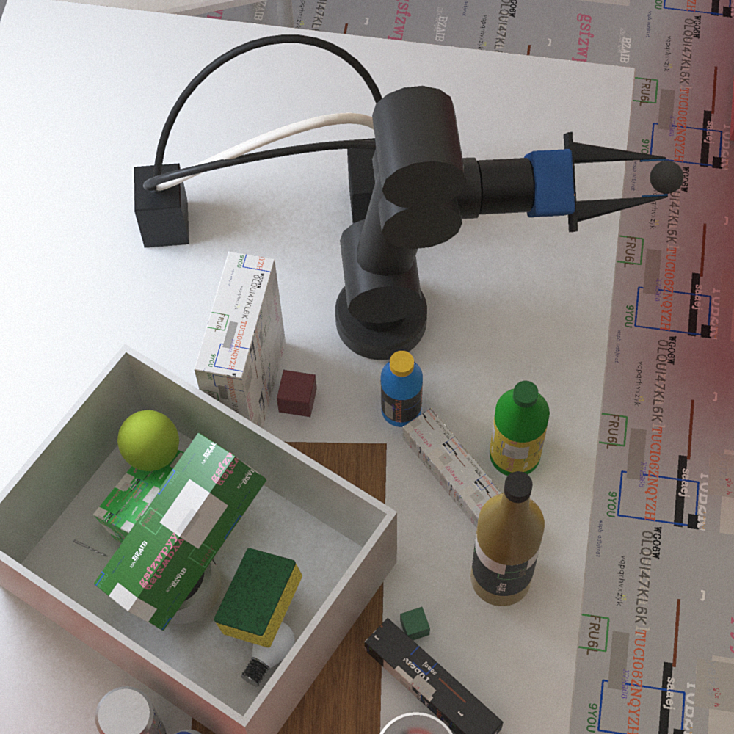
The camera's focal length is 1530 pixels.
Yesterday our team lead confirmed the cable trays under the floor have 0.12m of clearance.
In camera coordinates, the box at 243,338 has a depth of 1.83m.
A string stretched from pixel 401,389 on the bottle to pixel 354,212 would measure 0.3m.
